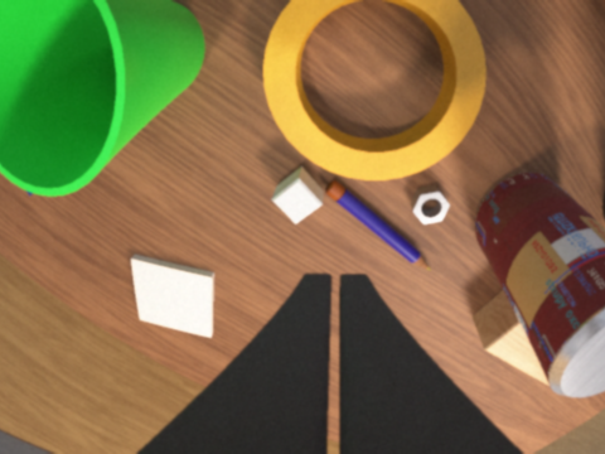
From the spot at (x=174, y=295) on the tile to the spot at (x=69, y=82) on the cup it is 166 millimeters.
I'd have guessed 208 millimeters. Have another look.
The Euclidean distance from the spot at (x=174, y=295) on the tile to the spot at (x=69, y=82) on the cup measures 166 millimeters.
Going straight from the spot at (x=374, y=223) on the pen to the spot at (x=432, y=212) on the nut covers 36 millimeters.
